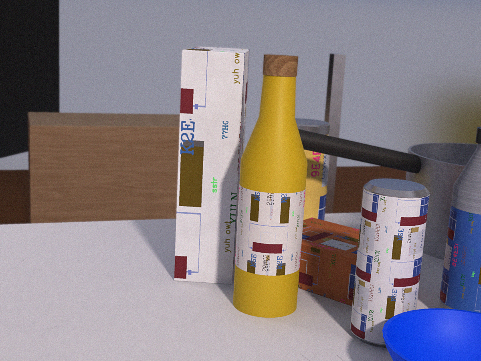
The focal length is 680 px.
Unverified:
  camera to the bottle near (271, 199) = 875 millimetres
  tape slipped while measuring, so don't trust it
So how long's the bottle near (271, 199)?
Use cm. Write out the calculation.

Distance ≈ 59.5 cm
Endpoints: (264, 317), (280, 55)
Size in pixels = sqrt((280 - 264)^2 + (317 - 55)^2) = 262 px
True size = distance * size in pixels / focal length = 59.5 * 262 / 680 = 22.9 cm
